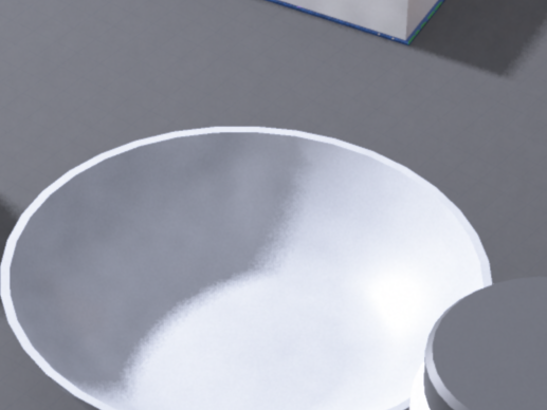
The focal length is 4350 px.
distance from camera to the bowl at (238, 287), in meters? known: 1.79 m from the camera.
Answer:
1.79 m
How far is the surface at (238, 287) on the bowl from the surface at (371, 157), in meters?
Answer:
~0.08 m
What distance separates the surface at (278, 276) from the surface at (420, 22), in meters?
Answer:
~0.19 m
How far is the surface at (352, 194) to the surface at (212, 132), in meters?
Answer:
~0.06 m
